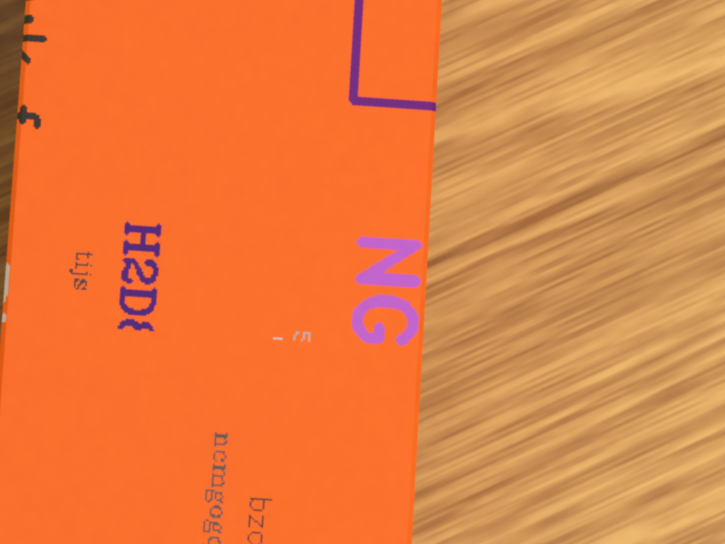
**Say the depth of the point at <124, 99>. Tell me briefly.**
Roughly 51 centimetres from the viewpoint.

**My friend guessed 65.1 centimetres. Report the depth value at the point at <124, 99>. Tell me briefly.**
51 centimetres from the camera.

